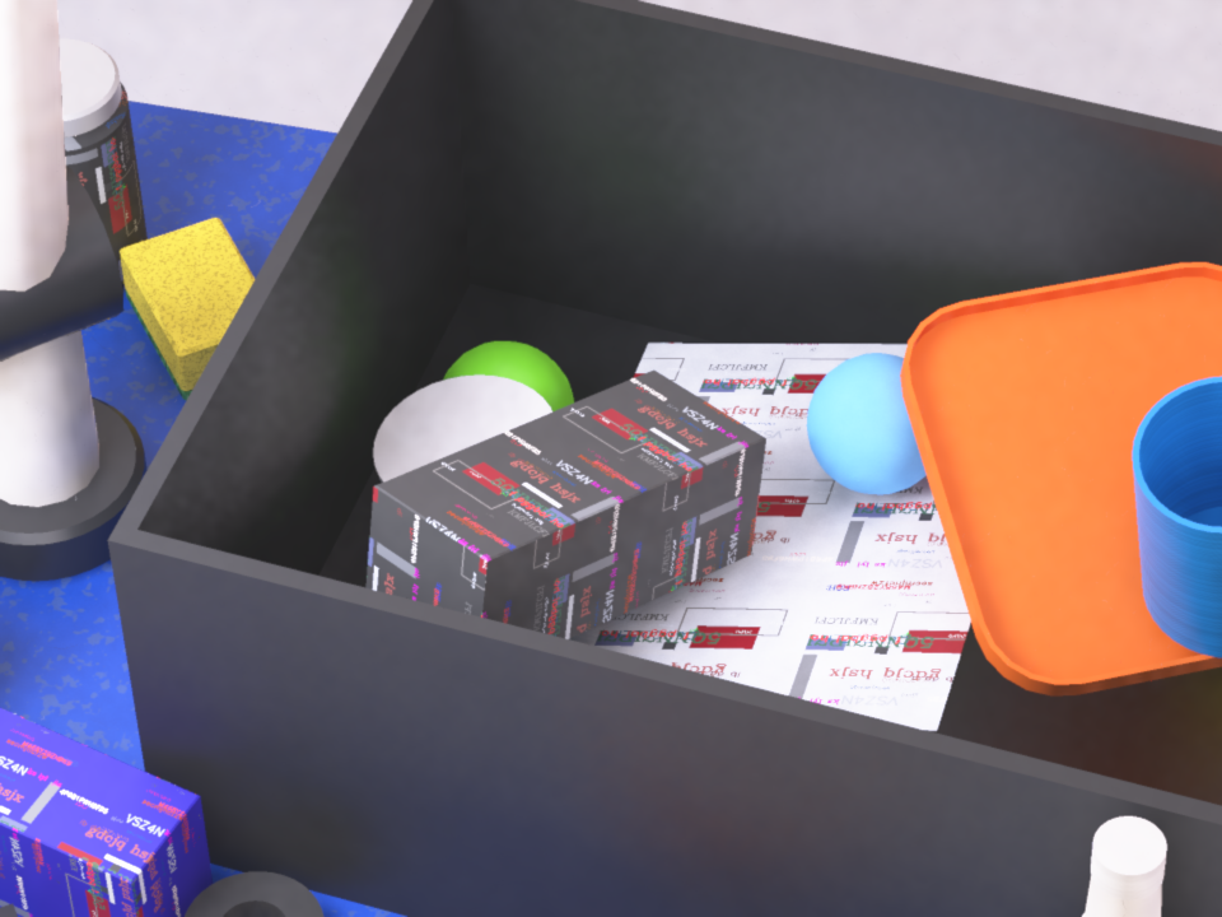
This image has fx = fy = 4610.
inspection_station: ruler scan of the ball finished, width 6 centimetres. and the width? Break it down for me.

Physical span: about 6.0 cm, as given
There's nothing to calculate: the width is 6.0 cm.
